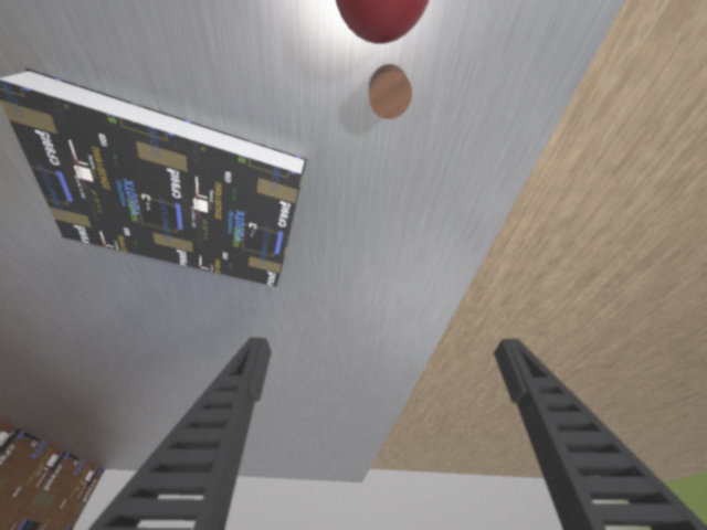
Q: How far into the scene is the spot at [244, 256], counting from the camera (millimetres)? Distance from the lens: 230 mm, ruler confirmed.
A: No need to estimate: it's 230 mm.
